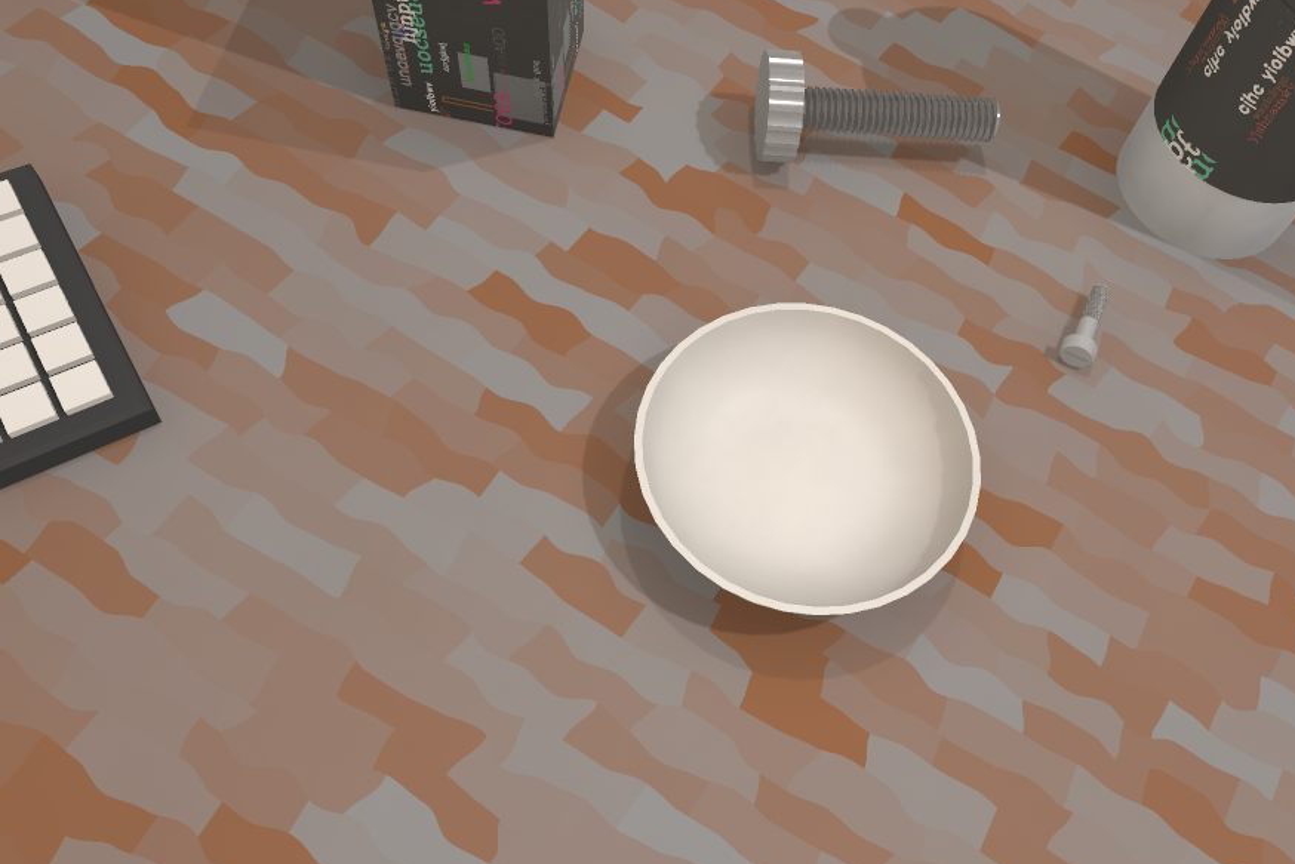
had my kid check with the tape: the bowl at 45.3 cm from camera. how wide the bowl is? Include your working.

Depth = 45.3 cm (from the question)
Edge pixels: (636, 459), (980, 459)
Span in the image = 980 - 636 = 344 px
Focal length ≈ 1080 px
Physical span = depth × span in the image / focal length = 45.3 × 344 / 1080 = 14.4 cm
